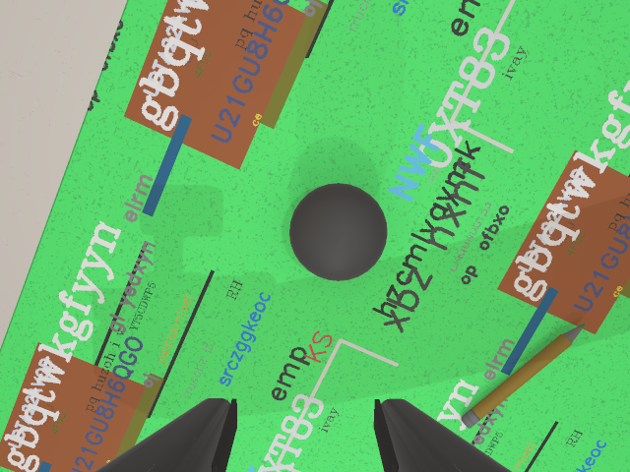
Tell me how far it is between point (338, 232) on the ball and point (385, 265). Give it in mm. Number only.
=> 87
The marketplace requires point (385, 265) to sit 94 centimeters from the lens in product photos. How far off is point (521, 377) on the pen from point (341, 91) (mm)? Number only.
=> 261
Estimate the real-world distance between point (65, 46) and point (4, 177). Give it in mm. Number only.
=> 368
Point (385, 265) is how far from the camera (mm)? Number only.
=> 348
